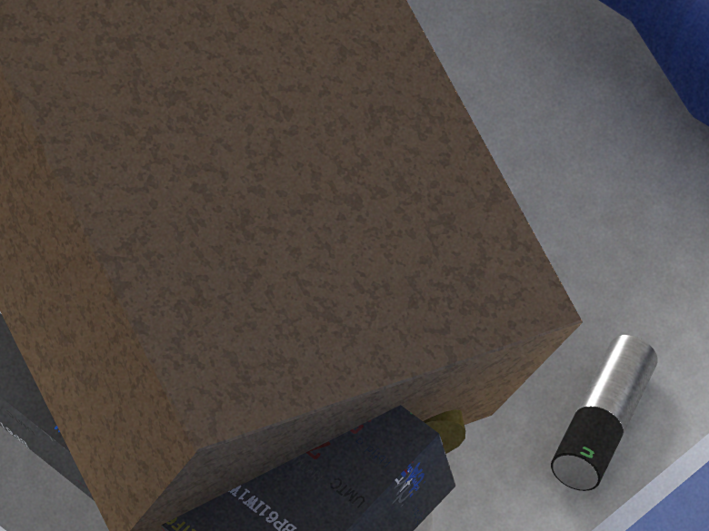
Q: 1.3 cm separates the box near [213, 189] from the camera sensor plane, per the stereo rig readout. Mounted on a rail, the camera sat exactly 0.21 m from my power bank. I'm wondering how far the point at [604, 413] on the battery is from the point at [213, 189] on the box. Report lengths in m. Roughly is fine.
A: About 0.3 m
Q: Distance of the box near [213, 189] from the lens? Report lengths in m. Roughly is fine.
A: Roughly 1.3 m. The 1.3 cm figure must have the wrong number or unit.
